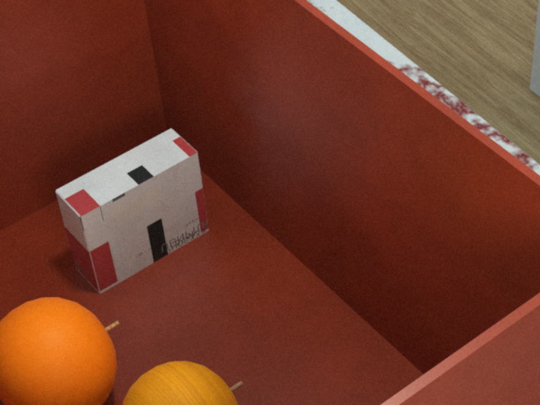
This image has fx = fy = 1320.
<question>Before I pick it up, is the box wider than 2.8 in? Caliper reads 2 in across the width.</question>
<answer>no</answer>
